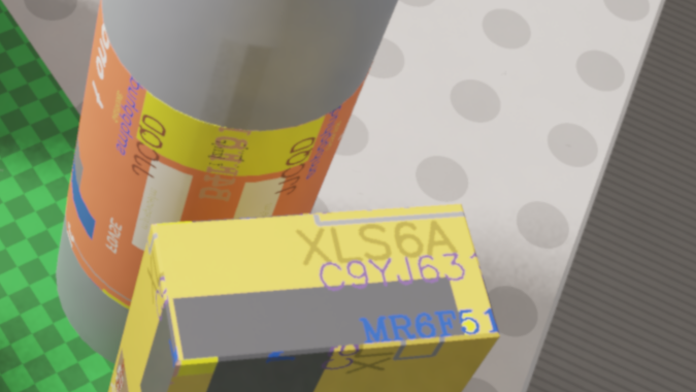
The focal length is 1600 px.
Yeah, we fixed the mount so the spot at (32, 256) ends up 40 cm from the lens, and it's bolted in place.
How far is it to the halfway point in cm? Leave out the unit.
20
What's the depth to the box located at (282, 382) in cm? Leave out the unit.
28
